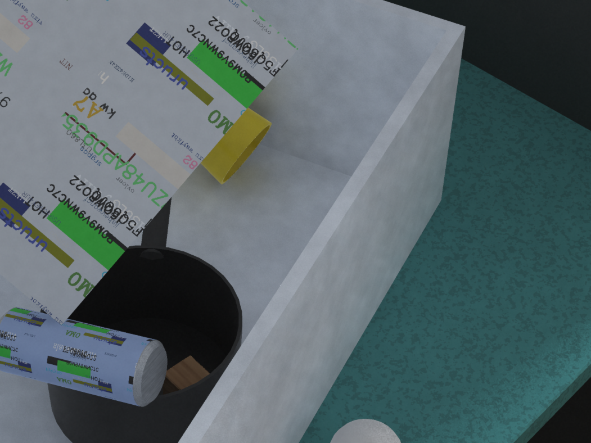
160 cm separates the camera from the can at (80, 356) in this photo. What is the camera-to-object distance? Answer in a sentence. In camera coordinates, the can at (80, 356) has a depth of 160 cm.
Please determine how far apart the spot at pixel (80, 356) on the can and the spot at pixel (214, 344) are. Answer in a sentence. The segment joining the spot at pixel (80, 356) on the can and the spot at pixel (214, 344) has a length of 28 cm.
